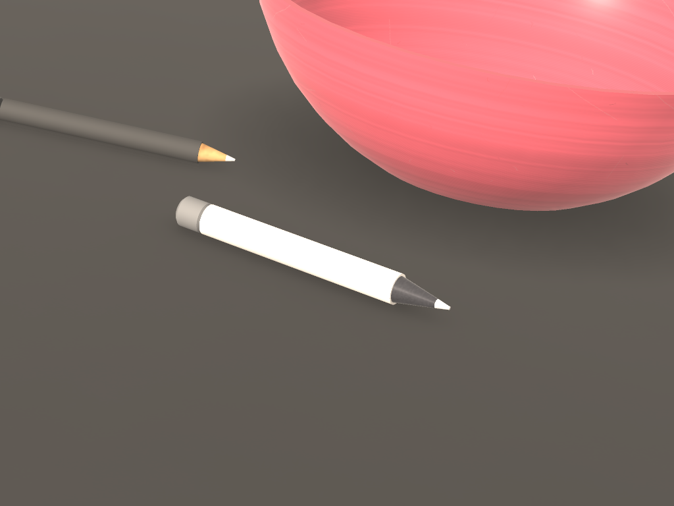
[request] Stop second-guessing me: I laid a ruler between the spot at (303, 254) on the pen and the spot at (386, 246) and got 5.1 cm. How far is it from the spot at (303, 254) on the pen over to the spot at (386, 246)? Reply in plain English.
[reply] It comes to 5.1 cm.
